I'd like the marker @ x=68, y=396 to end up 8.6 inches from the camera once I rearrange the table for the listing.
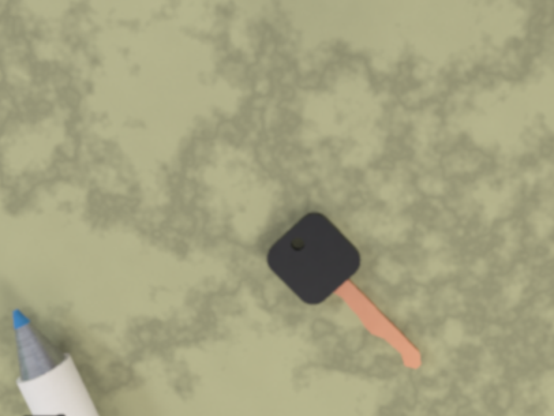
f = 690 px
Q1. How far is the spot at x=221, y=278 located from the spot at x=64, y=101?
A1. Approx. 2.7 inches.

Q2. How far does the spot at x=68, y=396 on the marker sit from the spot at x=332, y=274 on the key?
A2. Approx. 3.3 inches.

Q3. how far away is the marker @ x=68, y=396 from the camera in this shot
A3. Approx. 8.2 inches.

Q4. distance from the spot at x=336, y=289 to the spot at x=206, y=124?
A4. Approx. 2.4 inches.

